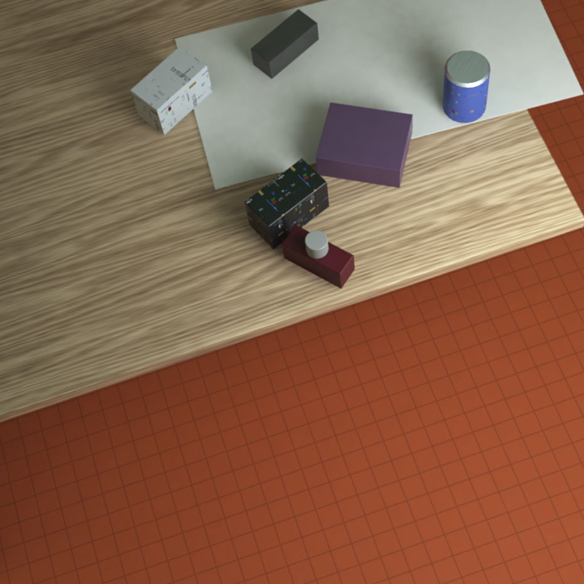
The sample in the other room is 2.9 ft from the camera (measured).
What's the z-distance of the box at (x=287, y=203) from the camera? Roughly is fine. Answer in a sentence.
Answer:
It's about 6 ft away.
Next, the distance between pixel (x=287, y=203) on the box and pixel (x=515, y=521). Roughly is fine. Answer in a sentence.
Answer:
It comes to 3 ft.
